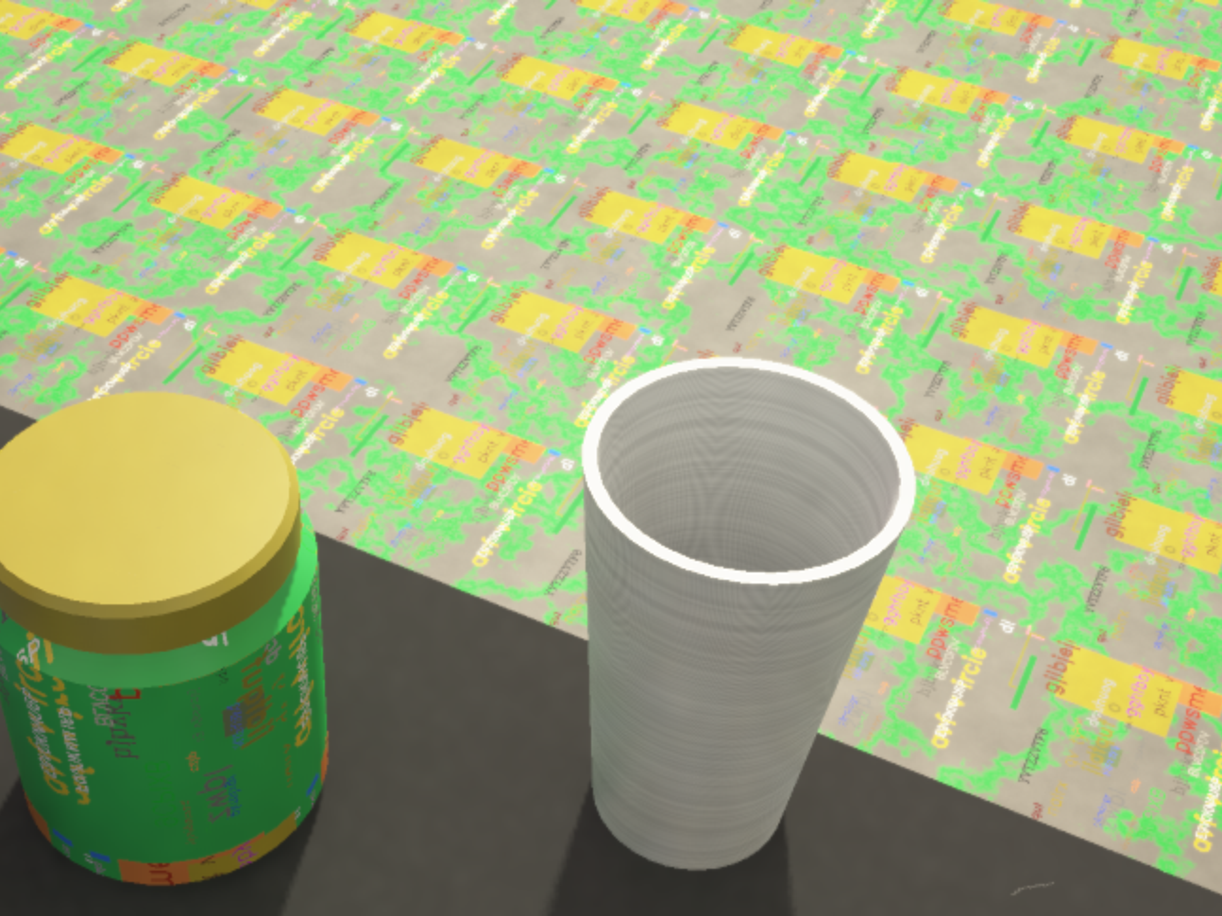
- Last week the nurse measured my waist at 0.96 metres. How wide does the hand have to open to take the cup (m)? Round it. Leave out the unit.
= 0.06
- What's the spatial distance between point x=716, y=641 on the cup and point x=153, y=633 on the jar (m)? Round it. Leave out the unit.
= 0.11
